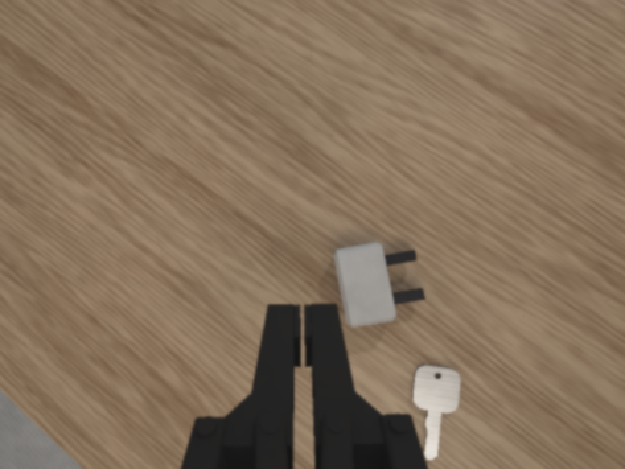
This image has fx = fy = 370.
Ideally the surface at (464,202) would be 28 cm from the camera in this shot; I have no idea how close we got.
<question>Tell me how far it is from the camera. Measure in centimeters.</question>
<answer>21.5 cm, roughly.</answer>
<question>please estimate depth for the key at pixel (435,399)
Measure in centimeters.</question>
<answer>21 cm.</answer>
